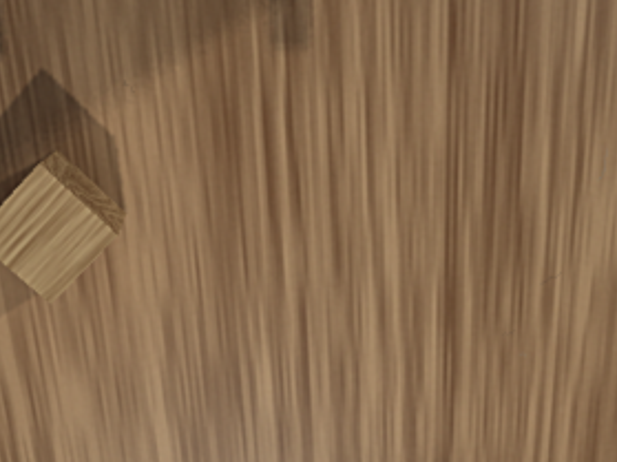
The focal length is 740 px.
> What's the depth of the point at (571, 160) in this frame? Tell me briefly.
About 271 millimeters from the camera.
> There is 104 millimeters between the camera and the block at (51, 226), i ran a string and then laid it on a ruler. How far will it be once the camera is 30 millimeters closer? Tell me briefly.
Going by the figure you gave, it's 74 millimeters.
